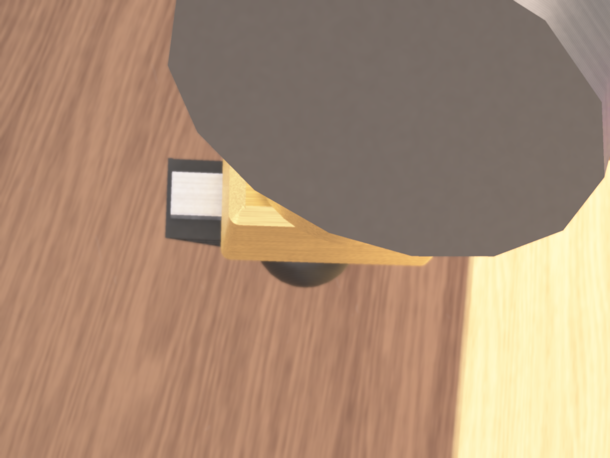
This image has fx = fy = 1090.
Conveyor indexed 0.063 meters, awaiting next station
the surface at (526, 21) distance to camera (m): 0.162
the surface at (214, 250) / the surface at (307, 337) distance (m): 0.191
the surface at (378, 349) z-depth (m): 1.421
